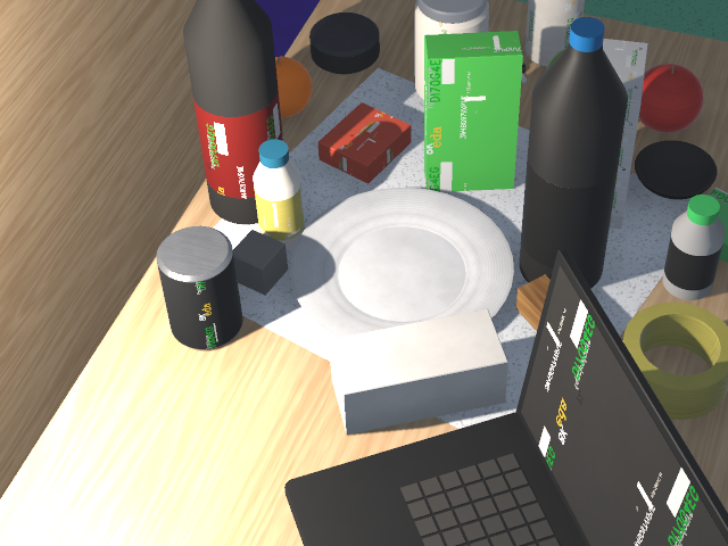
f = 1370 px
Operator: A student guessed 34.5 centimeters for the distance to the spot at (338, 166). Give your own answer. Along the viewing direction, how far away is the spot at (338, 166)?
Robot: 154.9 centimeters
